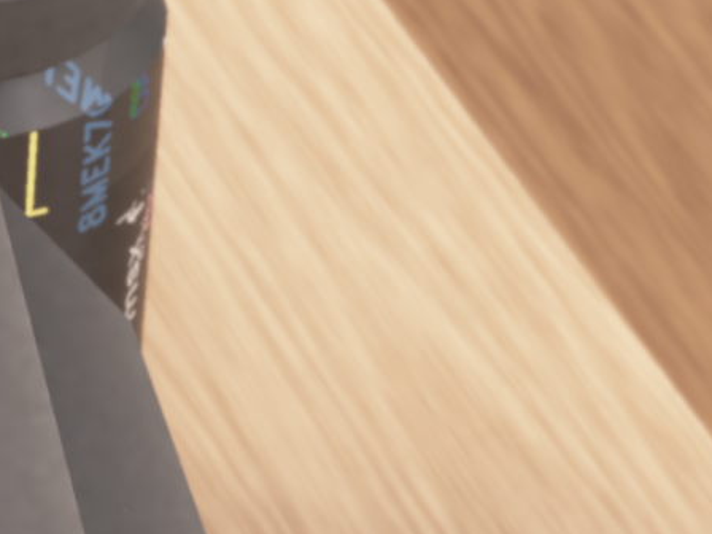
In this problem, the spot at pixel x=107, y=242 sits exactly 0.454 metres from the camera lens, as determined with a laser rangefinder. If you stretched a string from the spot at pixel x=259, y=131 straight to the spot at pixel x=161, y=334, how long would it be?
0.047 metres
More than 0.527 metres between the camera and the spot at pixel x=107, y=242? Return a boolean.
false
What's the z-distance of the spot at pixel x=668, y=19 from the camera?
1.663 metres
